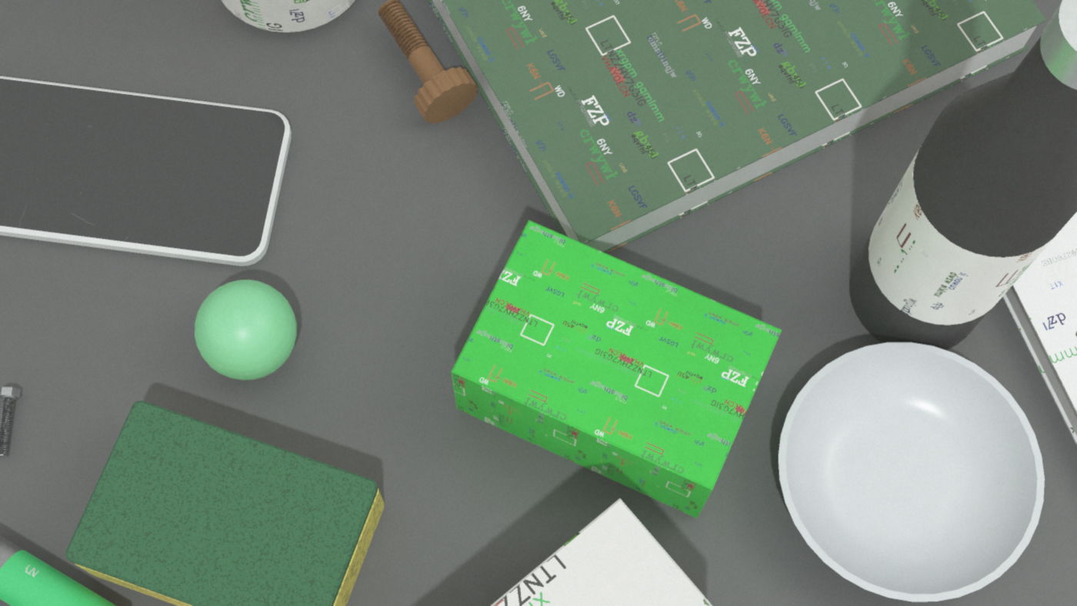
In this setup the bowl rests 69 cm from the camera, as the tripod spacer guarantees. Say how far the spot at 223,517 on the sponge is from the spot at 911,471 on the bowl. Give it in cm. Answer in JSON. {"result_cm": 32}
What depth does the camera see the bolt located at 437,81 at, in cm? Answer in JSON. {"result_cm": 73}
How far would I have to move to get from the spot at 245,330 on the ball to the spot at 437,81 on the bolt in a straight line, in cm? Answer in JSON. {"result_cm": 16}
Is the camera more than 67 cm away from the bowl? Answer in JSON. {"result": true}
